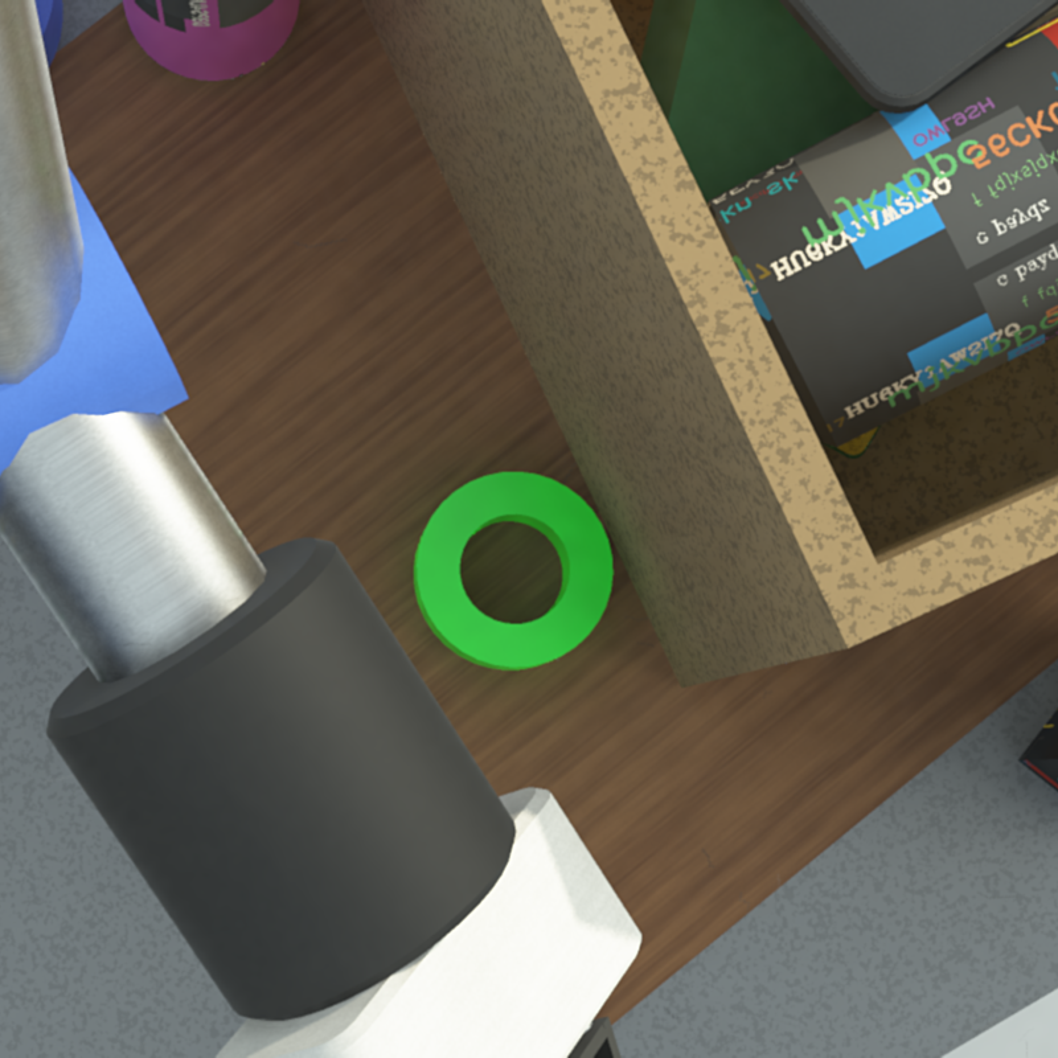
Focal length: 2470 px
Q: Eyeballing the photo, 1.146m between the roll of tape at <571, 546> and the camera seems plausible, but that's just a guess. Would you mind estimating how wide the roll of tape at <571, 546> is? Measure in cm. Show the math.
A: Depth ≈ 71.3 cm
Edges: (414, 571), (611, 571)
Apparent size = 611 - 414 = 197 px
Actual size = depth · apparent size / focal length = 71.3 · 197 / 2470 = 5.7 cm
